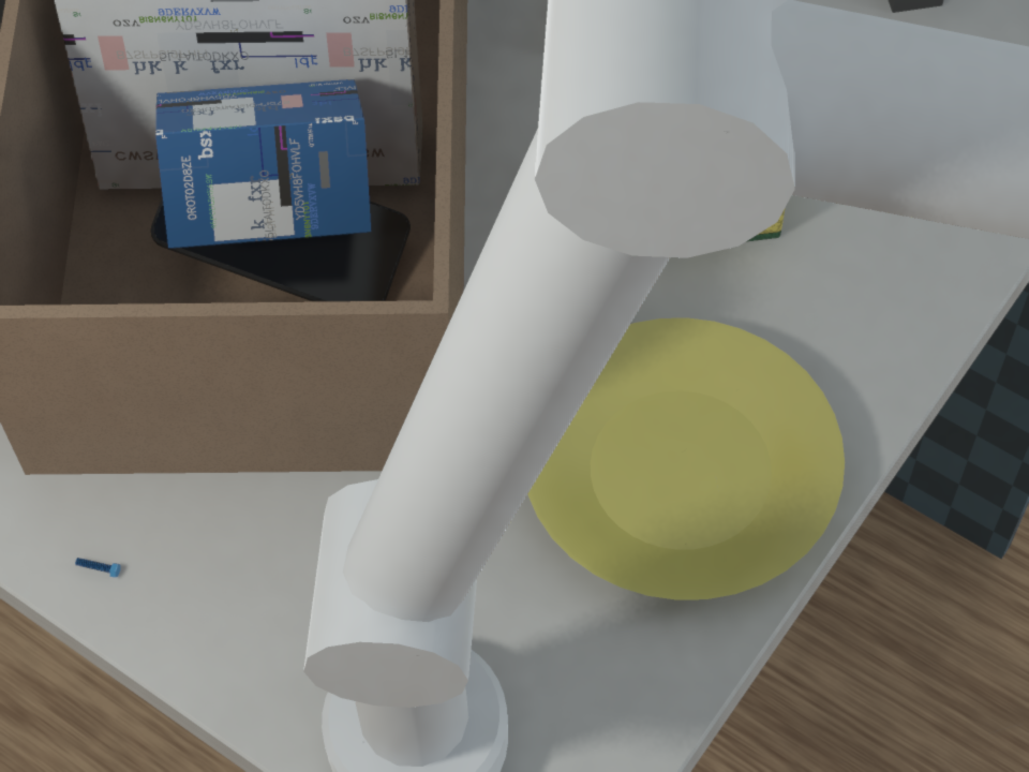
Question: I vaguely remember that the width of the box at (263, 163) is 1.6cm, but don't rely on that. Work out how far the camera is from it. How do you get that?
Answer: Real size ≈ 11.8 cm
Edge pixels: (159, 171), (365, 154)
Size in the image = sqrt((365 - 159)^2 + (171 - 154)^2) = 207 px
Focal length ≈ 2000 px
Distance = focal length * real size / size in the image = 2000 * 11.8 / 207 = 114.0 cm
